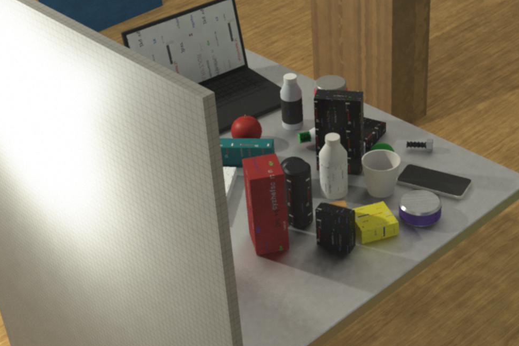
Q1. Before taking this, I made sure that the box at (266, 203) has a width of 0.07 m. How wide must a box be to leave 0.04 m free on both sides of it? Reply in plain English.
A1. That would be 0.15 m.

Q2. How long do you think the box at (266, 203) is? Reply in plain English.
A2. 0.18 m end to end.

